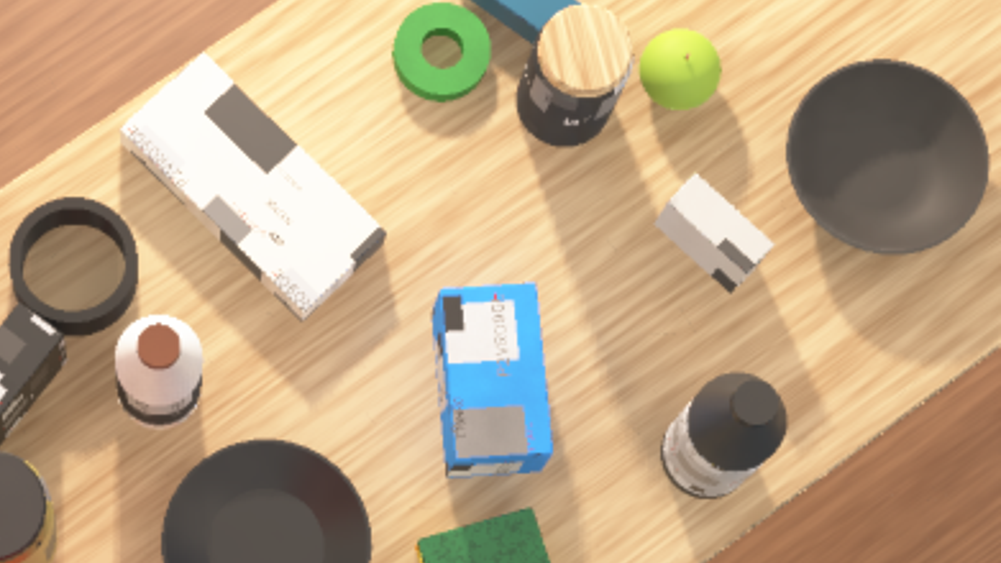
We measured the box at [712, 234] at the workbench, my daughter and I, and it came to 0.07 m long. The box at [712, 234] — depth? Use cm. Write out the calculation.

True size = 7.0 cm, as given
Edges: (674, 198), (754, 270)
Size in pixels = √((754 − 674)² + (270 − 198)²) = 108 px
Focal length ≈ 3100 px
Distance = focal length × true size / size in pixels = 3100 × 7.0 / 108 = 200.9 cm
